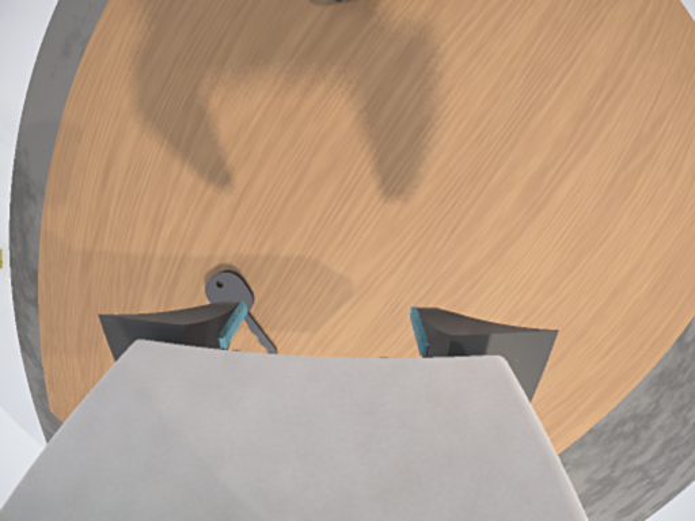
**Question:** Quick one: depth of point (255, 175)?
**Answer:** 0.136 m

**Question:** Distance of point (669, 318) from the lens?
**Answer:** 0.146 m

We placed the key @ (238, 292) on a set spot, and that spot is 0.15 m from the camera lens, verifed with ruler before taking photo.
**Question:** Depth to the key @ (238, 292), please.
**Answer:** 0.15 m

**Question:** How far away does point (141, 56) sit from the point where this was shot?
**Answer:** 0.112 m

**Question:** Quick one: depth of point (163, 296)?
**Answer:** 0.159 m

